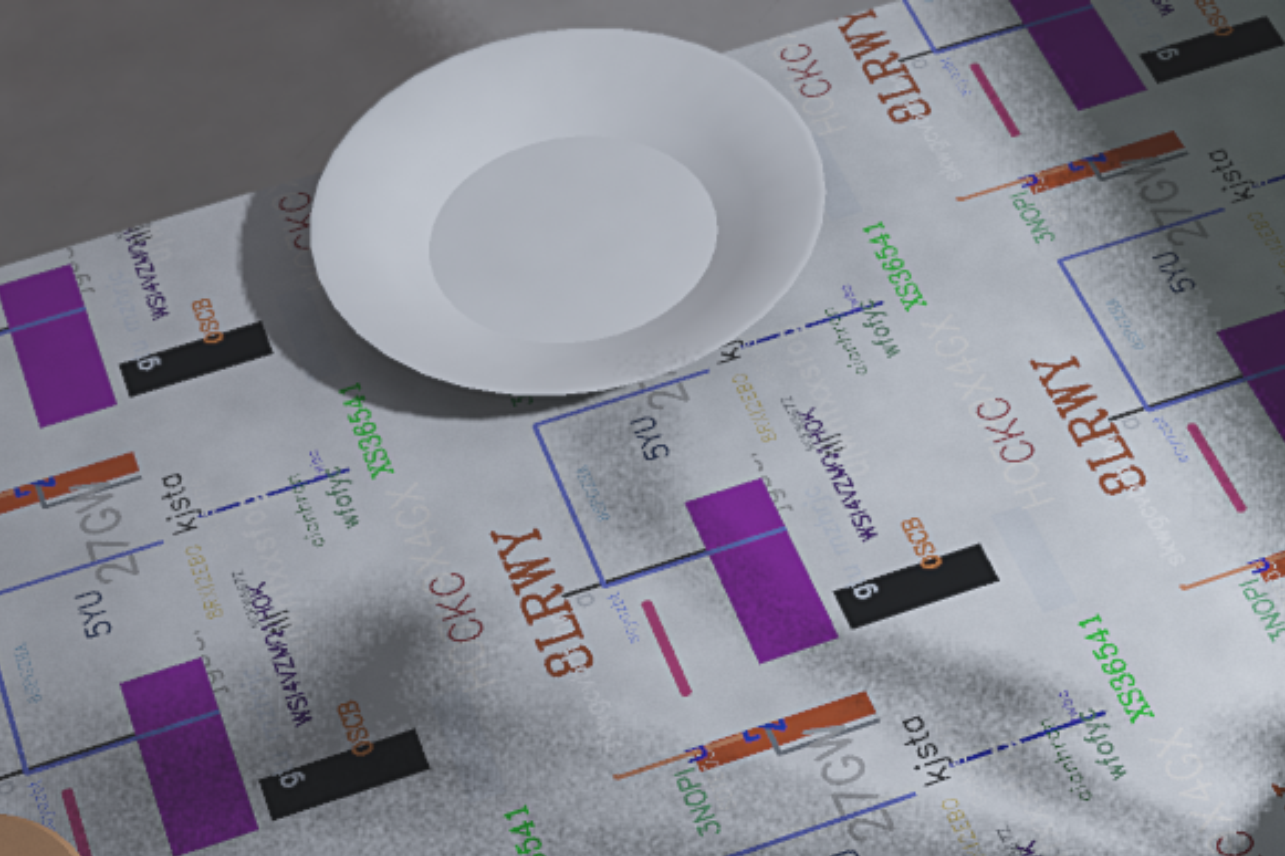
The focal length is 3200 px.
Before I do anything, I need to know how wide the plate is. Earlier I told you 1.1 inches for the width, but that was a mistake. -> That'd be about 7 inches.
